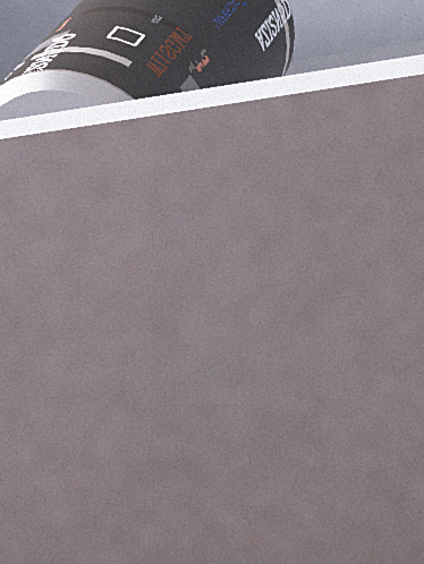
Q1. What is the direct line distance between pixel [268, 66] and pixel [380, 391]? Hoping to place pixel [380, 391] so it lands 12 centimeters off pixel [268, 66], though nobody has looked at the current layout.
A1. About 16.7 centimeters

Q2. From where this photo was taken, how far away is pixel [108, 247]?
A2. About 49.5 centimeters

